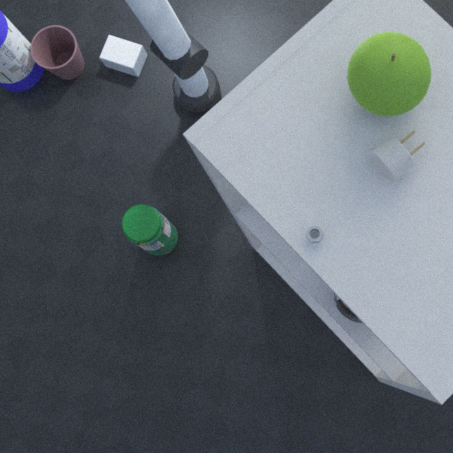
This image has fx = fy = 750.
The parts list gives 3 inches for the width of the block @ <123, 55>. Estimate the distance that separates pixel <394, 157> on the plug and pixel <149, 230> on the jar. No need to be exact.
26 inches
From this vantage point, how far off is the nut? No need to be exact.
26 inches
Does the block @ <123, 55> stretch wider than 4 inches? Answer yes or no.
No
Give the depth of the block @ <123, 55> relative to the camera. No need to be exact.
55 inches
